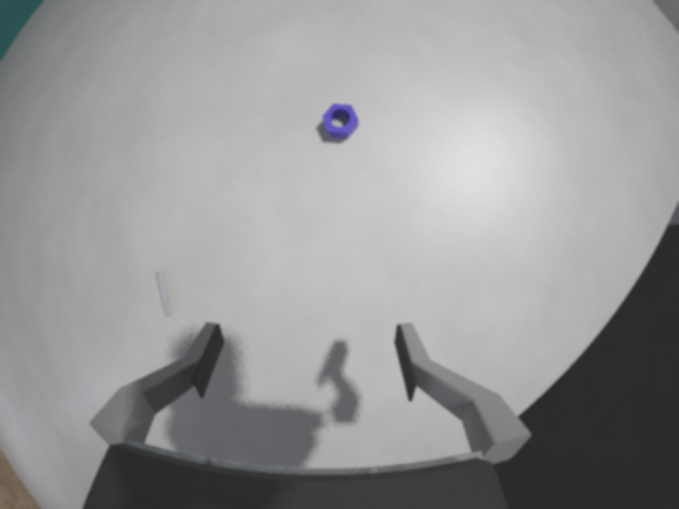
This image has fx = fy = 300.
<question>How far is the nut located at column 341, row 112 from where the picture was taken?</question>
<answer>16.7 cm</answer>
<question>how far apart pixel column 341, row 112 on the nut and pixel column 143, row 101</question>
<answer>17 cm</answer>
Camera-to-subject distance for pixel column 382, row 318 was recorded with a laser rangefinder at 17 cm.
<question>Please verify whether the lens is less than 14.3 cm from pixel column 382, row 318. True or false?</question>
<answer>false</answer>
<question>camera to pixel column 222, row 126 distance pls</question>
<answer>17.7 cm</answer>
